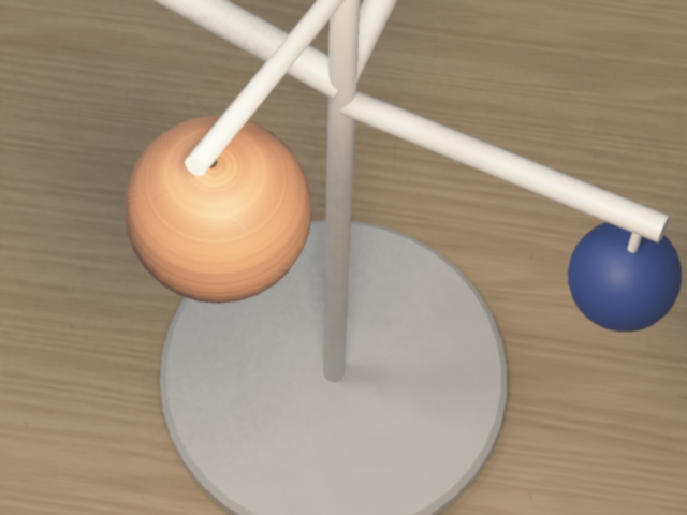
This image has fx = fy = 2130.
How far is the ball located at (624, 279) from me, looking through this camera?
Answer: 0.725 m
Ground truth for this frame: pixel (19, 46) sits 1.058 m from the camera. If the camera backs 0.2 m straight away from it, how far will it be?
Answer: 1.258 m
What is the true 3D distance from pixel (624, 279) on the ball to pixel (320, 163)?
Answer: 0.324 m
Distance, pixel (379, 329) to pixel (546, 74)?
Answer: 0.169 m
